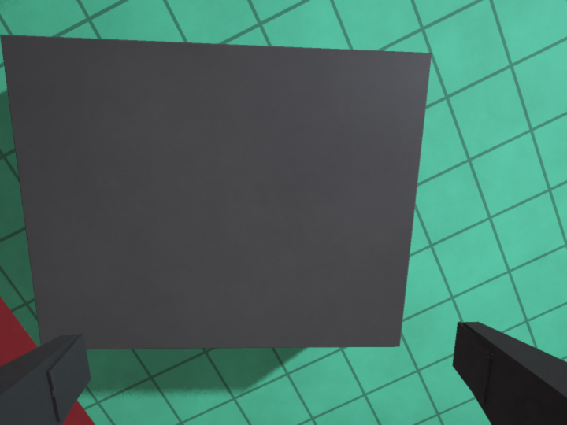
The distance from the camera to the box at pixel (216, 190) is 21 cm.
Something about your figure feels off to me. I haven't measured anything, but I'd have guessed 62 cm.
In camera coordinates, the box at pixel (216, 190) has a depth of 21 cm.
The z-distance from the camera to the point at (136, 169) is 21 cm.
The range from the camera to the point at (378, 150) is 21 cm.
